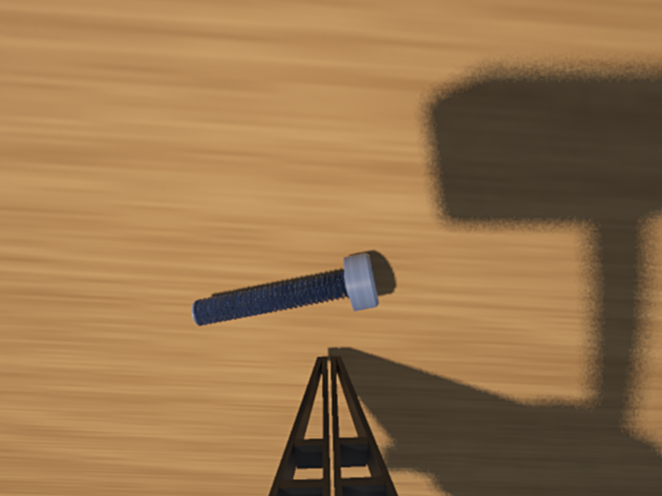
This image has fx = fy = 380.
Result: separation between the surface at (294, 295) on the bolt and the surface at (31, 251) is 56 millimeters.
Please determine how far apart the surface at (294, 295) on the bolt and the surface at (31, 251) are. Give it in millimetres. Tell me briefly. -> That's given as 56 mm.
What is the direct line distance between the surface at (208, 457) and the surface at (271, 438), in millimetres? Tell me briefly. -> I get 23 mm.
